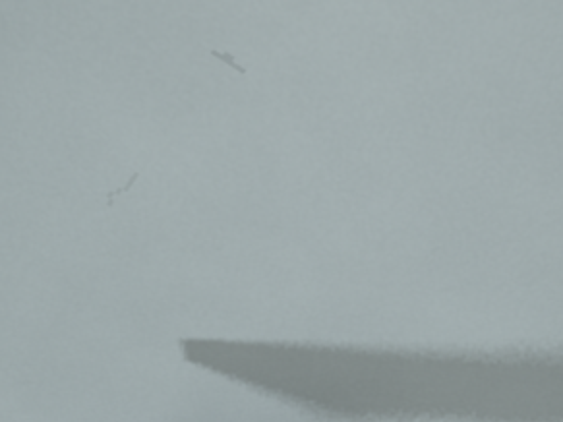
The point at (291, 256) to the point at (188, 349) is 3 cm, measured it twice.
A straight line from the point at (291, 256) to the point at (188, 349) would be 3 cm long.
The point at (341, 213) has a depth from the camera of 11.1 cm.
